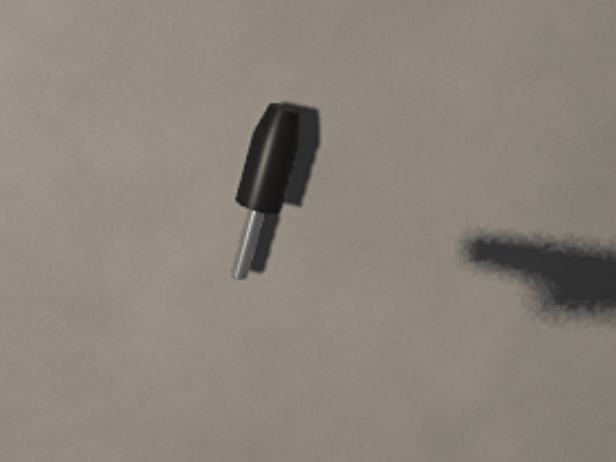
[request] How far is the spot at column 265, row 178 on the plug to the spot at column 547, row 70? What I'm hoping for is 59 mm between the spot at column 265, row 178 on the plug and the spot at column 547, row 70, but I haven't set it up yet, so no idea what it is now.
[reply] The direct distance between the spot at column 265, row 178 on the plug and the spot at column 547, row 70 works out to 66 mm.
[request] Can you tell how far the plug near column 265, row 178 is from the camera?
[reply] Relative to the camera, the plug near column 265, row 178 sits at a depth of 204 mm.
